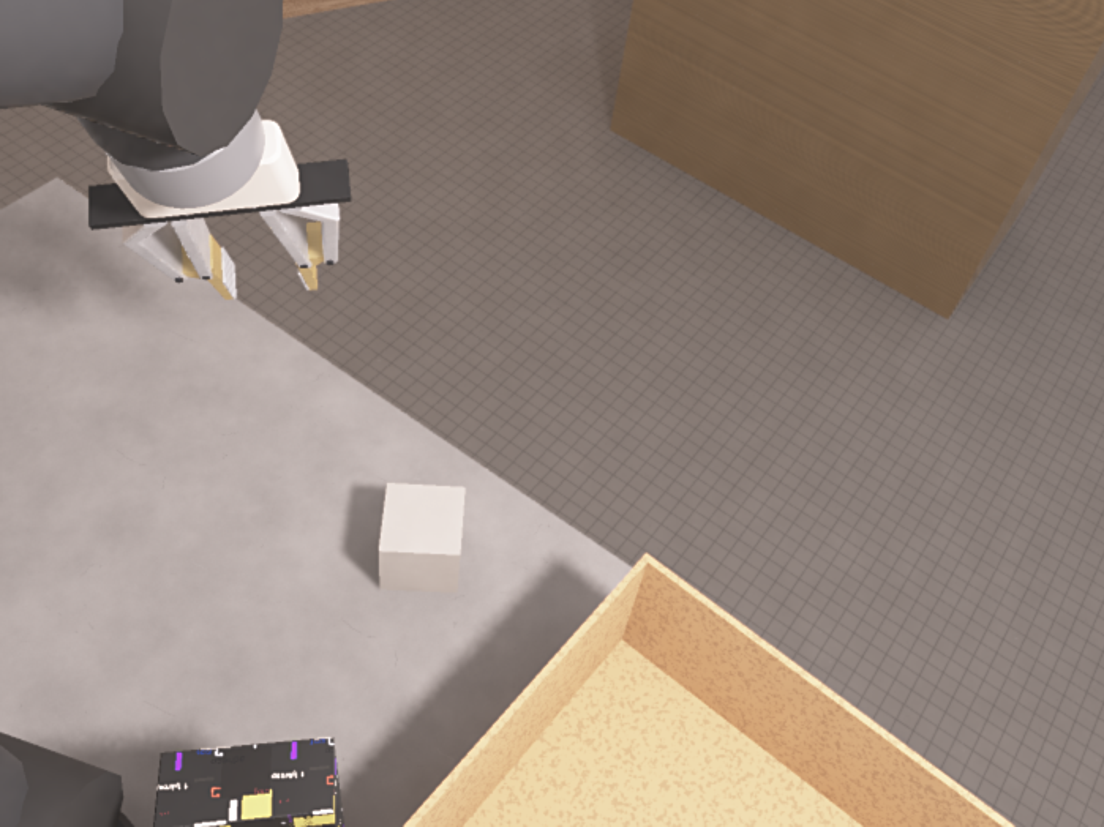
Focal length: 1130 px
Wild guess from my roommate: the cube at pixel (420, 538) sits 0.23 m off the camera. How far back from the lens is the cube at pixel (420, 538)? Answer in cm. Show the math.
Real size ≈ 5.6 cm
Edges: (382, 535), (460, 541)
Size in the image = √((460 - 382)² + (541 - 535)²) = 78 px
Depth = focal length × real size / size in the image = 1130 × 5.6 / 78 = 81.1 cm
